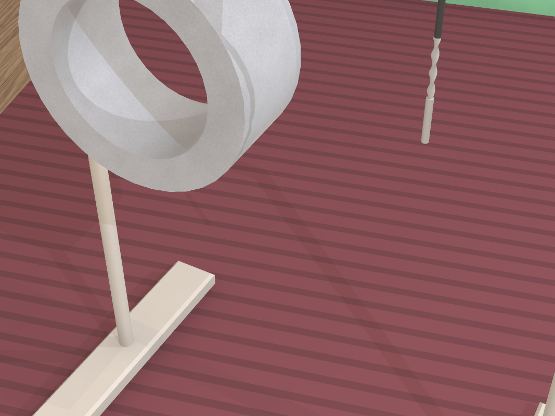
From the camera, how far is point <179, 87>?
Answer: 0.846 m
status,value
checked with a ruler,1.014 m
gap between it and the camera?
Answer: 1.014 m
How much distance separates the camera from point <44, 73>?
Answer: 0.48 m
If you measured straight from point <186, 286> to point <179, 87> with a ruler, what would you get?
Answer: 0.33 m
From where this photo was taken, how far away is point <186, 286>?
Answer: 0.749 m
